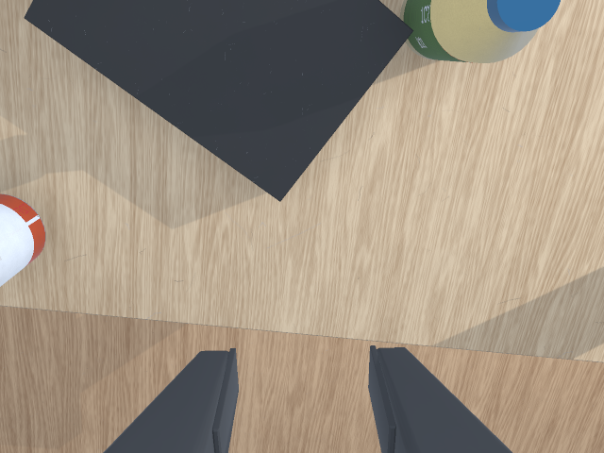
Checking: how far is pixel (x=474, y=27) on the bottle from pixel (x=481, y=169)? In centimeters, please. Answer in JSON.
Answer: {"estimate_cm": 17.4}
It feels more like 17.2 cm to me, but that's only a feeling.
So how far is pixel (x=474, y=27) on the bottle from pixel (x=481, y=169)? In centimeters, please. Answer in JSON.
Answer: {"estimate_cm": 17.4}
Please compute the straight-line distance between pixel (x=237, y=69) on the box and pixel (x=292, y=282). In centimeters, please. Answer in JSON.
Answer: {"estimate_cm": 19.6}
